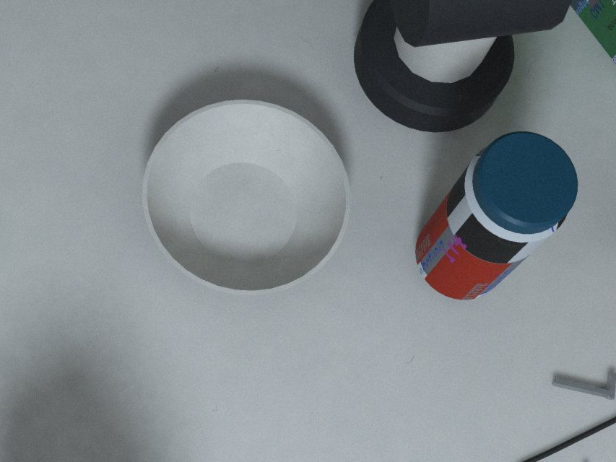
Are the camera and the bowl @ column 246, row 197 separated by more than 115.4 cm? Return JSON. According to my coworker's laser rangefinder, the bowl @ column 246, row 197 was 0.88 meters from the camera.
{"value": false}
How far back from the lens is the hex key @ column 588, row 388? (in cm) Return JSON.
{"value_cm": 86.6}
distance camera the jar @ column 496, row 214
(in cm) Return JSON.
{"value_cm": 71.9}
